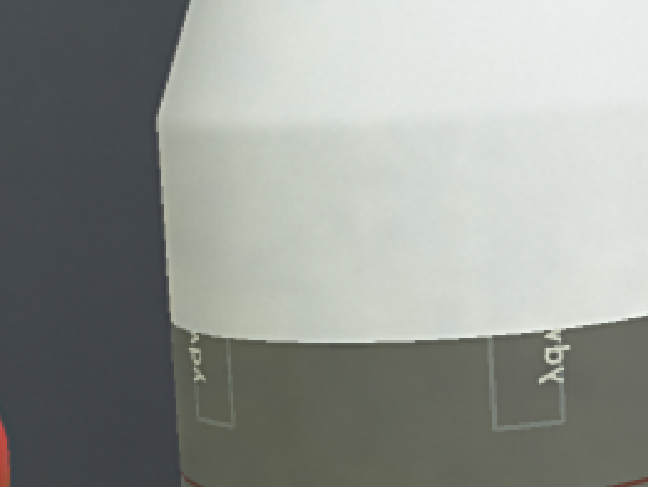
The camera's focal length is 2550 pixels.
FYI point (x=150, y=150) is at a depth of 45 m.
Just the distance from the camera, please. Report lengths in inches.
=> That 45 m doesn't fit this picture. I'd estimate 45.3in.
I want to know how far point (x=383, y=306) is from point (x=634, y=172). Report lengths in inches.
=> Around 1.2in
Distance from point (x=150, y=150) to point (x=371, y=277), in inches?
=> Around 35.2in
